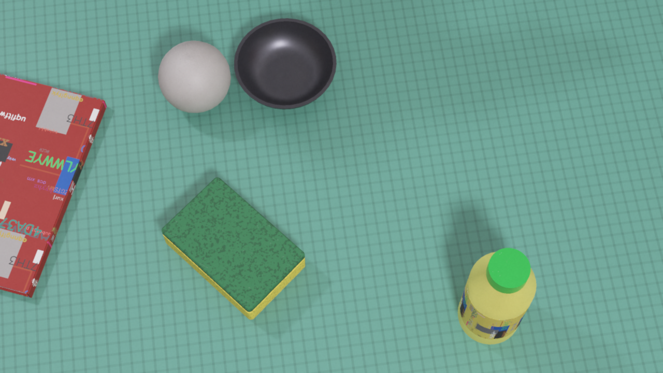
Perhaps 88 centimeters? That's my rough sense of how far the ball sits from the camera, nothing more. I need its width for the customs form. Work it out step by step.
Distance: about 96.4 cm
Endpoints: (168, 51), (220, 102)
Apparent span = sqrt((220 - 168)^2 + (102 - 51)^2) = 73 px
Focal length: about 1170 px
Real span = distance * apparent span / focal length = 96.4 * 73 / 1170 = 6.0 cm
